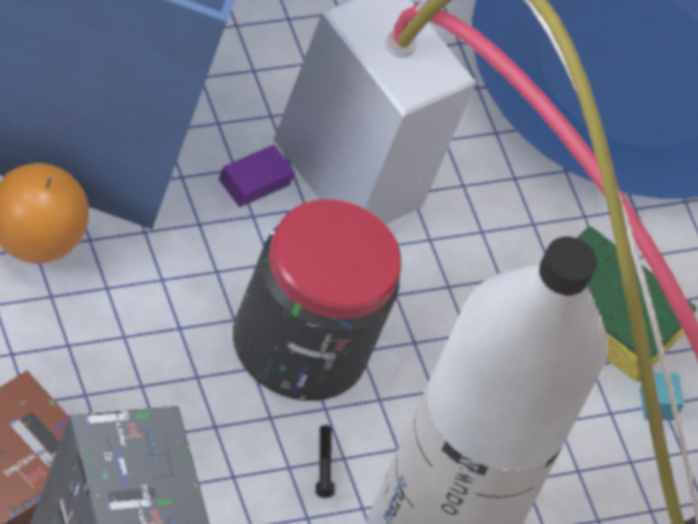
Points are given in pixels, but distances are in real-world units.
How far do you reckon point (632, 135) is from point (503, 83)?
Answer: 9 cm
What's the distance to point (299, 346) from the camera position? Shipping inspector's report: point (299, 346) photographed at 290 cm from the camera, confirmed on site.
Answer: 290 cm
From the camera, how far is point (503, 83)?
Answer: 312 cm
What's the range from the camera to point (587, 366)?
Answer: 272 cm
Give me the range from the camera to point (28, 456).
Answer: 285 cm
